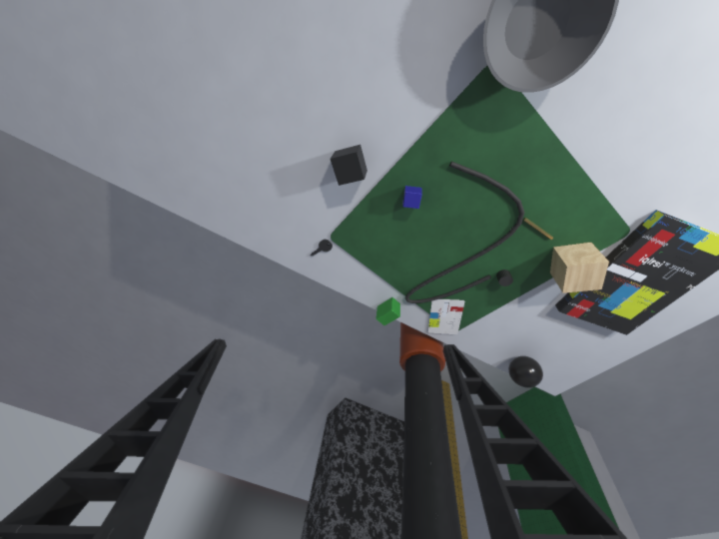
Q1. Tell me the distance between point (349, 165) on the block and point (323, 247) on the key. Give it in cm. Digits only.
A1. 15.3

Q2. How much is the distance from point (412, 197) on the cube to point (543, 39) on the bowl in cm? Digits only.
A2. 19.6

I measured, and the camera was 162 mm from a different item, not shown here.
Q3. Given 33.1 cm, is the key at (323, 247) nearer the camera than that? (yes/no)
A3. no

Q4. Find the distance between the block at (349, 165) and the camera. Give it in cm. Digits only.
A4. 36.2

